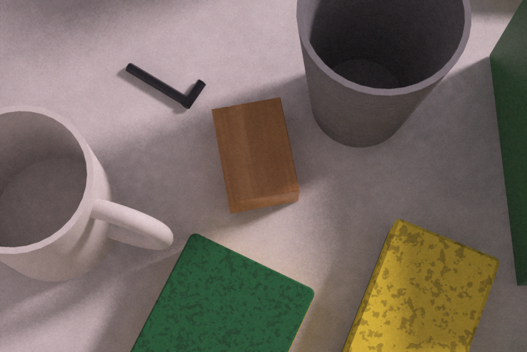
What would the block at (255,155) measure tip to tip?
Roughly 57 mm
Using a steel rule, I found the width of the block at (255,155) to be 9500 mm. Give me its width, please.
That 9500 mm doesn't fit this picture. I'd estimate 38 mm.
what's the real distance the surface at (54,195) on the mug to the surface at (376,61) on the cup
Roughly 196 mm
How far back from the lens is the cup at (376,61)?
Roughly 501 mm
